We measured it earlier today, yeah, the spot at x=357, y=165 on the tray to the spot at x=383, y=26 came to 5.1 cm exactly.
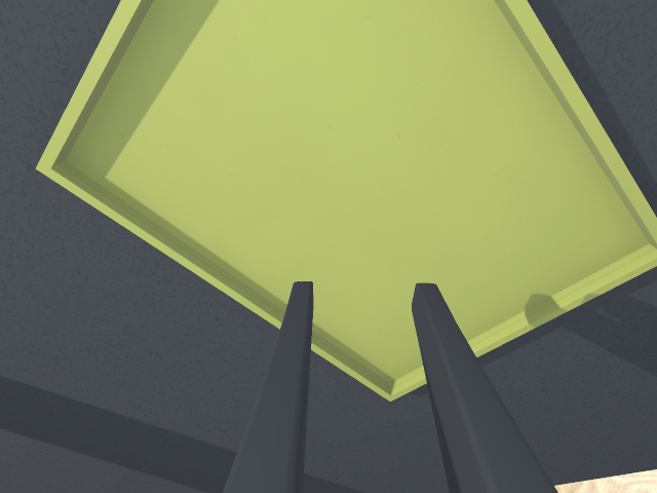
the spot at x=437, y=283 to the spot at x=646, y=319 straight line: 12.4 cm
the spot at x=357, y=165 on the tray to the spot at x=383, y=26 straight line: 5.1 cm
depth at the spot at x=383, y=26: 12.1 cm
